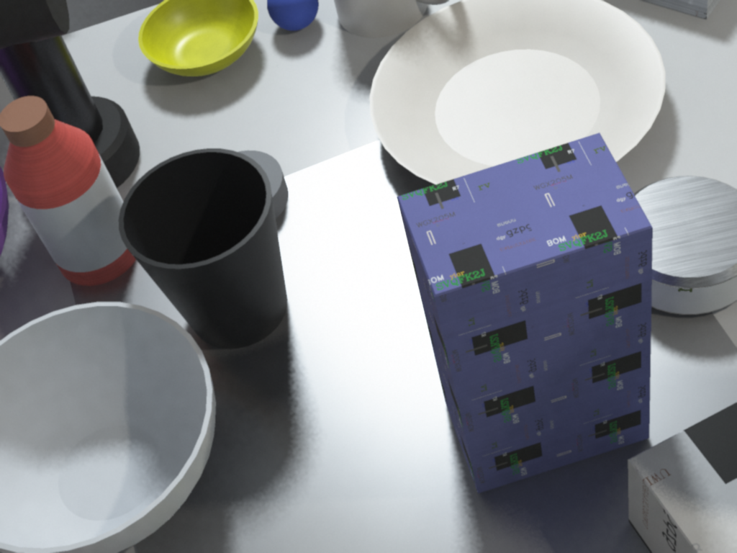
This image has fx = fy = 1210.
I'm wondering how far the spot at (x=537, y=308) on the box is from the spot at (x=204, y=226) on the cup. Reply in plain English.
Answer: My estimate is 28 centimetres.
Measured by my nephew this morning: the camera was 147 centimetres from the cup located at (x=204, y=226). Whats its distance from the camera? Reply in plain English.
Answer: That's 147 centimetres.
